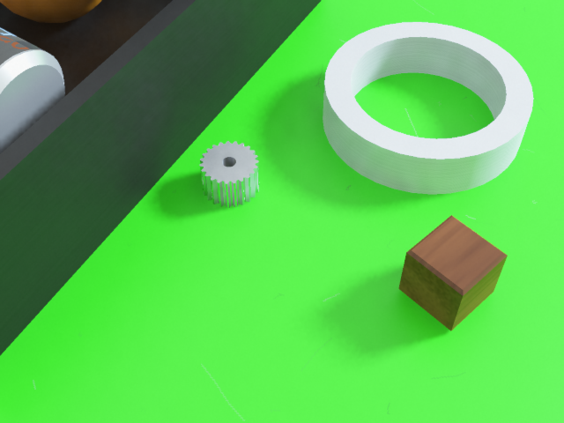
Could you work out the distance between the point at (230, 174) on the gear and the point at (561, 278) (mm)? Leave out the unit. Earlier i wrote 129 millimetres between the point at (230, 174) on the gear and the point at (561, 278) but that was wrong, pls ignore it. 152
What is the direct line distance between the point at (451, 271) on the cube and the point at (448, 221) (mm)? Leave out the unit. 25
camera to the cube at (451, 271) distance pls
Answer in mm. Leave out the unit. 293
